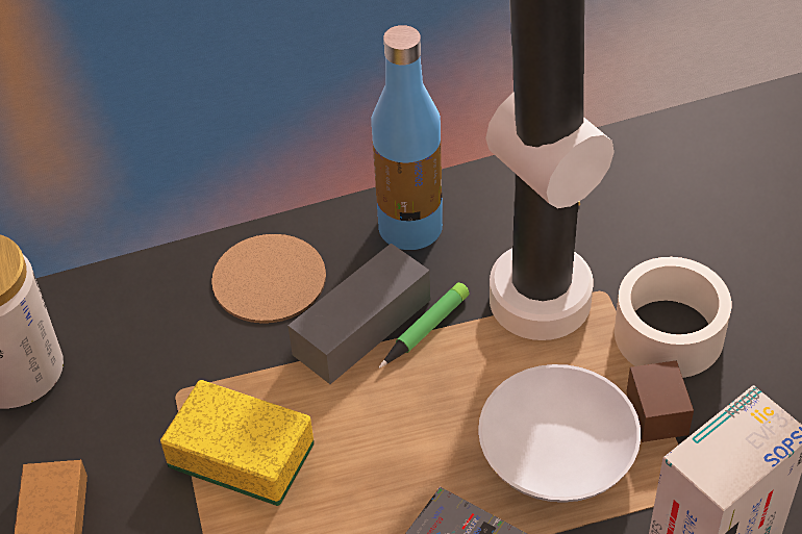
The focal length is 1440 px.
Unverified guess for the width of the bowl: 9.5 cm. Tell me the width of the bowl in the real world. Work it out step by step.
Depth ≈ 117.0 cm
Endpoints: (479, 433), (640, 433)
Size in the image = 640 − 479 = 161 px
Real size = depth × size in the image ÷ focal length = 117.0 × 161 ÷ 1440 = 13.1 cm
